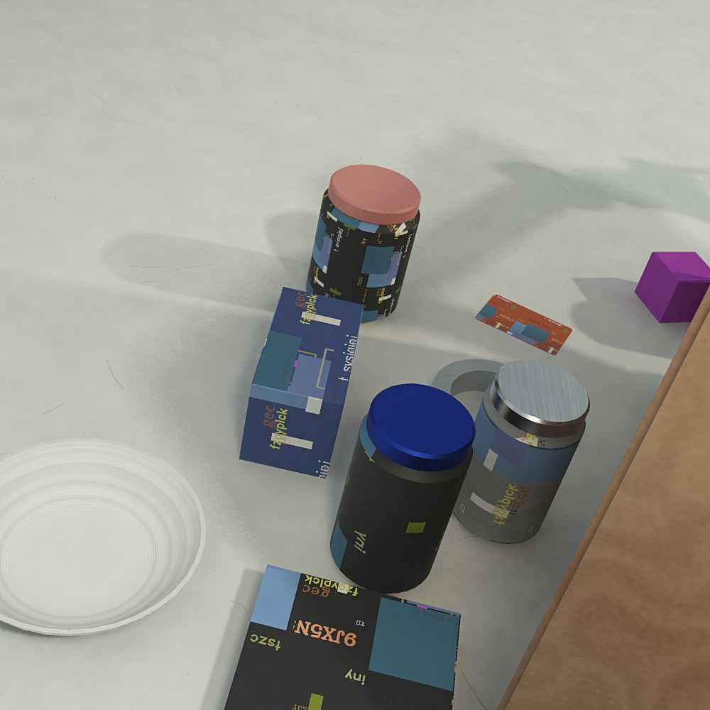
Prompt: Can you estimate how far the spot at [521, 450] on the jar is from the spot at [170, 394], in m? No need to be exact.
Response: 0.29 m

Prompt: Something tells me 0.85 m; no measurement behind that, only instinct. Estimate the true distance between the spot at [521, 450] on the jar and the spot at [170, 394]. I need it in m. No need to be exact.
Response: 0.29 m

